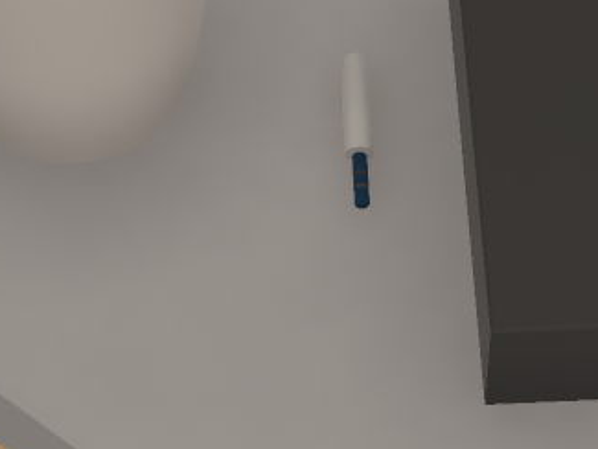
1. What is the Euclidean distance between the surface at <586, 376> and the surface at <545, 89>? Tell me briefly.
It comes to 2.6 inches.
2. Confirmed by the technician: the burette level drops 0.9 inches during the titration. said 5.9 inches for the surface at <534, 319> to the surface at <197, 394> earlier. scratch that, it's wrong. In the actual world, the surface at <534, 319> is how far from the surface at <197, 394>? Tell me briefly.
Close to 3.1 inches.
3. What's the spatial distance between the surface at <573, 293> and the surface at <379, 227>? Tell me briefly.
roughly 2.5 inches
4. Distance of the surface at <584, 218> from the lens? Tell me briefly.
30.2 inches from the camera.
